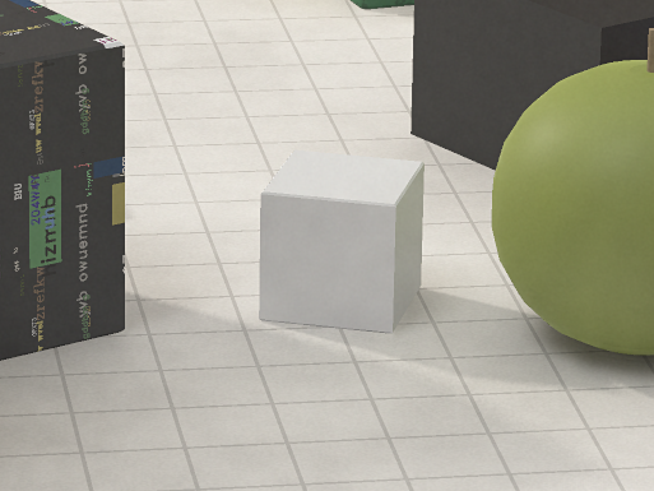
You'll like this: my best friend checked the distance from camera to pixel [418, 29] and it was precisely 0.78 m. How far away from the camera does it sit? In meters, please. 0.78 m.
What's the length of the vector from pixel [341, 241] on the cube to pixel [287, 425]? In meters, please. 0.048 m.
